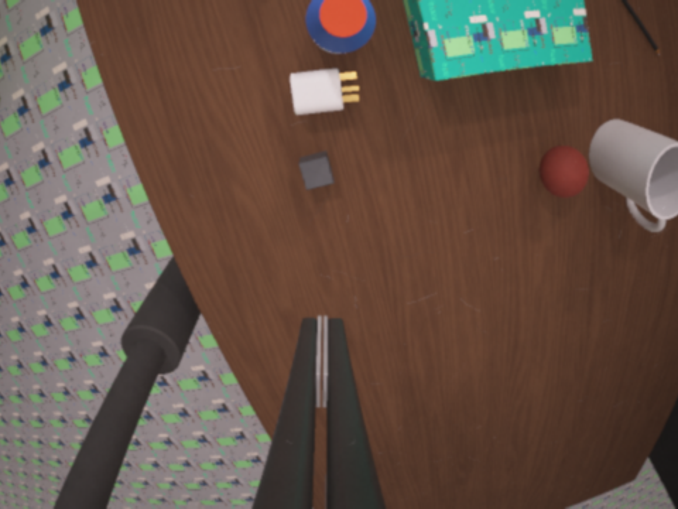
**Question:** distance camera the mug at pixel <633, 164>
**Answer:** 333 mm

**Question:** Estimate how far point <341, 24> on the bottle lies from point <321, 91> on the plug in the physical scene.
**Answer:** 116 mm

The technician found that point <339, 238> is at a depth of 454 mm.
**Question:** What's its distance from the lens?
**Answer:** 454 mm

